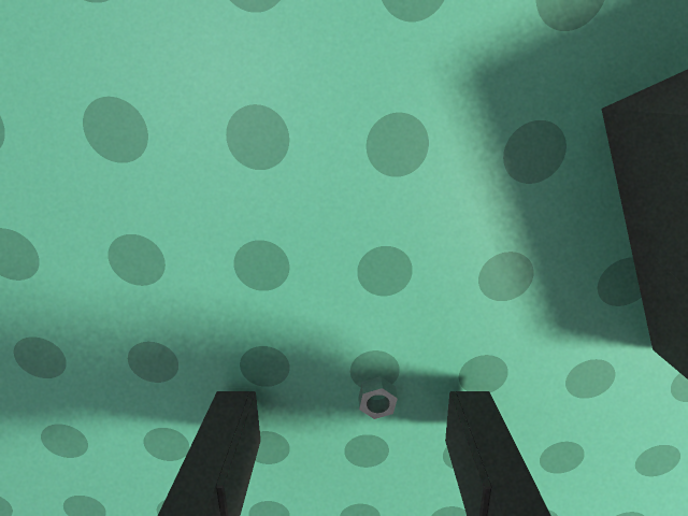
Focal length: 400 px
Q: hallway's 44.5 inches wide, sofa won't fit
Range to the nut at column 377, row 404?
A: 6 inches.
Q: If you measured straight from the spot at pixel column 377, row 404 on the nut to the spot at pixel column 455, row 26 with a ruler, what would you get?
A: 5 inches.
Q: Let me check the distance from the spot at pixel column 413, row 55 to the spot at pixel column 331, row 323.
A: 3.4 inches.
